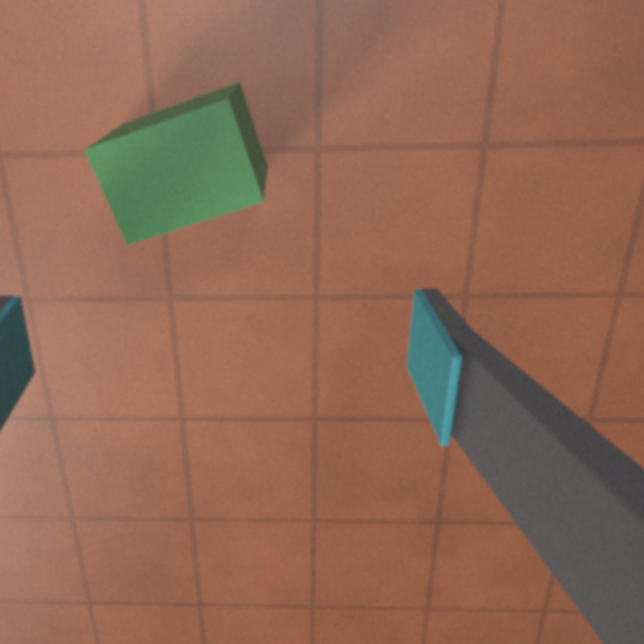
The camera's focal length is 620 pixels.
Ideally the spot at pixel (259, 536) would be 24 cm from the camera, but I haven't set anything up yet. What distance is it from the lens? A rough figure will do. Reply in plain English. The camera sees the spot at pixel (259, 536) at a depth of 27 cm.
